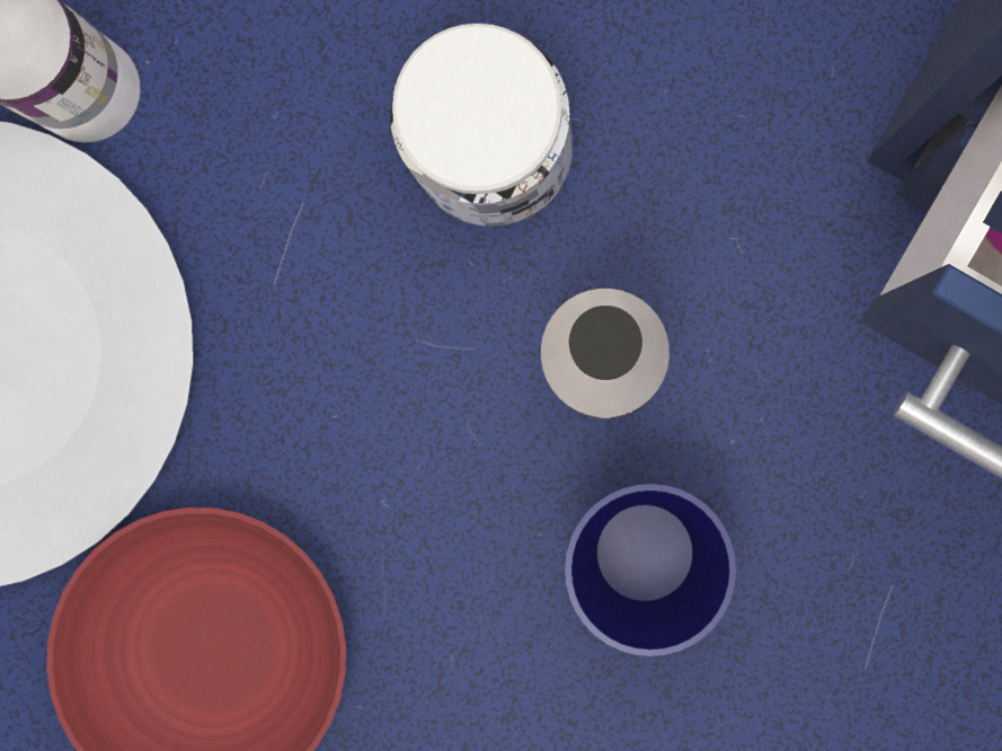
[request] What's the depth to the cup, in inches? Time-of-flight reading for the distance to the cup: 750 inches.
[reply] I think there's been a mix-up: it looks like 33.5 inches, not 750 inches.
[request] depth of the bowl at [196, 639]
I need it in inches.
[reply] 33.4 inches
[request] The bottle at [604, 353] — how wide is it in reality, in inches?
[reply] 2.3 inches
